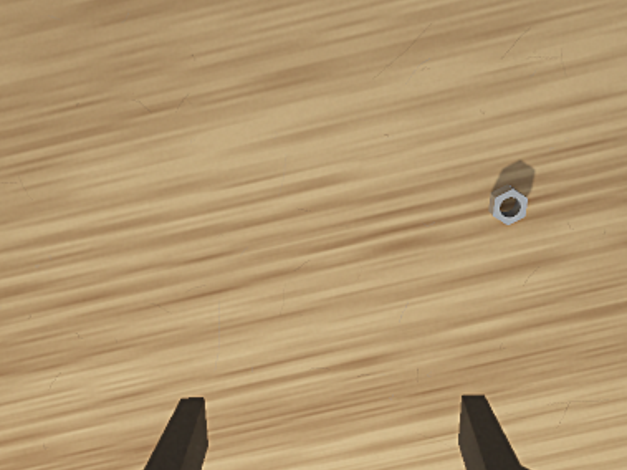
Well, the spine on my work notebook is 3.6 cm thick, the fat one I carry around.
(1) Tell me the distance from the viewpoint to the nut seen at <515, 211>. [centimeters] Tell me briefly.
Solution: About 28.9 cm from the camera.
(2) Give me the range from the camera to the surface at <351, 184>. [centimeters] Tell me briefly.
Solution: Roughly 29 cm from the viewpoint.
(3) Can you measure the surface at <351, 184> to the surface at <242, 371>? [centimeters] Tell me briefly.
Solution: I'd say 12 cm.
